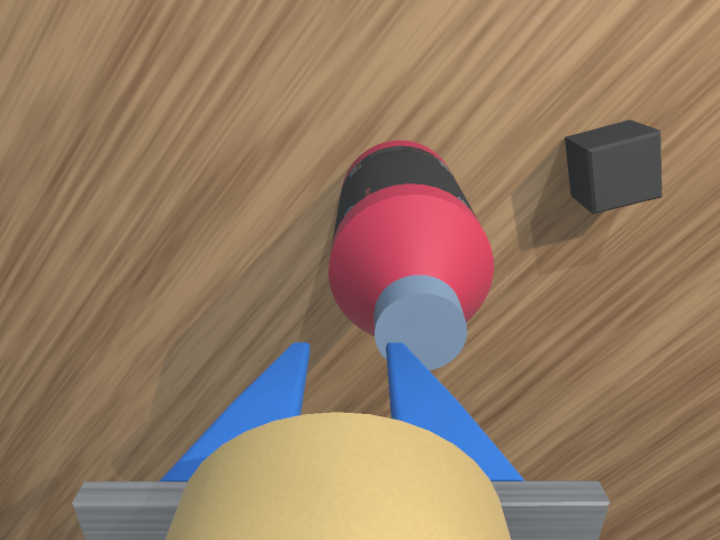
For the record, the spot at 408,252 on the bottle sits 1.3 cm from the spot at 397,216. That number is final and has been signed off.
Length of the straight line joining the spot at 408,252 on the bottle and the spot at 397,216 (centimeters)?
1.3 cm.
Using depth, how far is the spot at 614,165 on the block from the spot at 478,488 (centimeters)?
17.4 cm.
